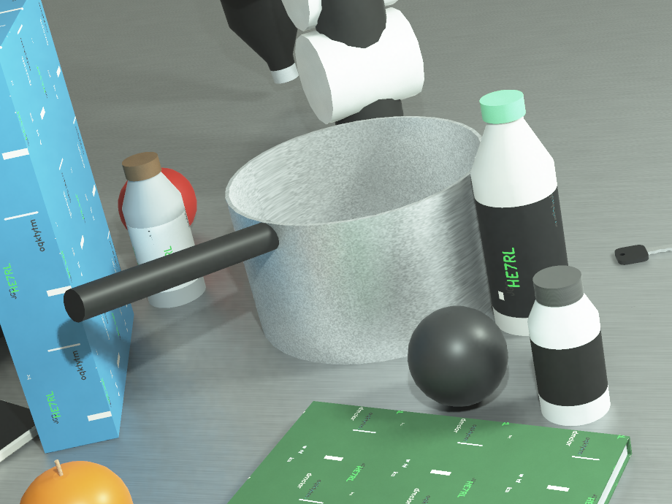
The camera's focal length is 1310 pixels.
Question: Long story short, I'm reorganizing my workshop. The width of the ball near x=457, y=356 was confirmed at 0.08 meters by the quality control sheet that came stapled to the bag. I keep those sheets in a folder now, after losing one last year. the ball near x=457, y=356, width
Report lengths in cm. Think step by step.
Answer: Real span ~ 8.0 cm (given)
No estimate is needed, so the answer is 8.0 cm.
